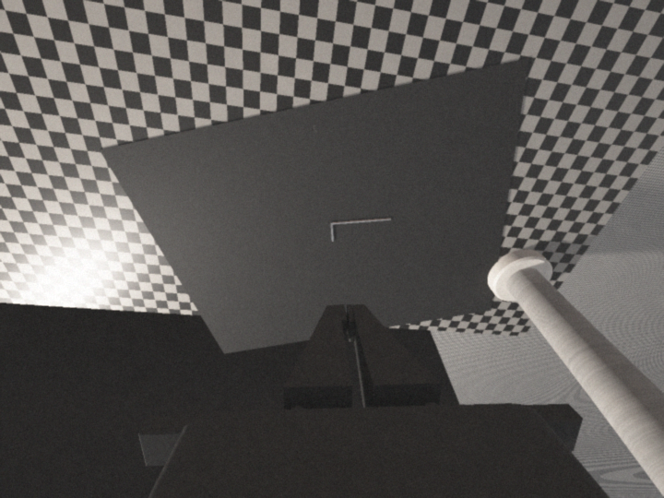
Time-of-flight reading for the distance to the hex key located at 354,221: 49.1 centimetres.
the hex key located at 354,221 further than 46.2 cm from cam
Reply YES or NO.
YES.

